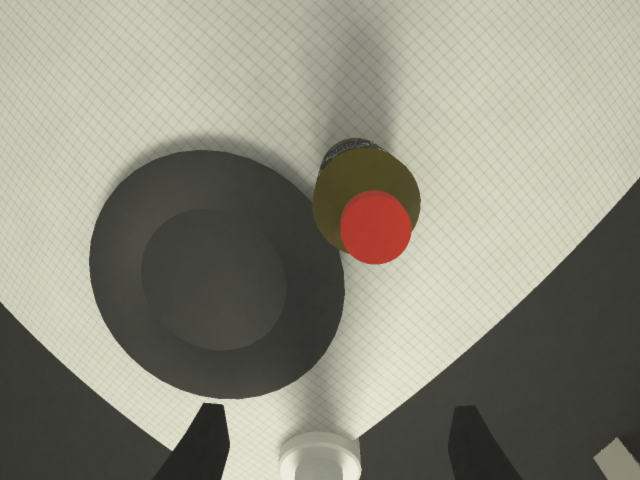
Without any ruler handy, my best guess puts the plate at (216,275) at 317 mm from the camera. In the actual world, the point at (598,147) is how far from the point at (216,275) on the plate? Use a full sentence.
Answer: The straight-line distance between the point at (216,275) on the plate and the point at (598,147) is 364 mm.
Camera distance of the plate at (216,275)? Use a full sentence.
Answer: In camera coordinates, the plate at (216,275) has a depth of 372 mm.
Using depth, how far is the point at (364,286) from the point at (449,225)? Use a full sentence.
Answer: Measured point to point, the point at (364,286) and the point at (449,225) are 90 mm apart.
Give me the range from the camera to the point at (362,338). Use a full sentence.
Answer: The camera sees the point at (362,338) at a depth of 390 mm.
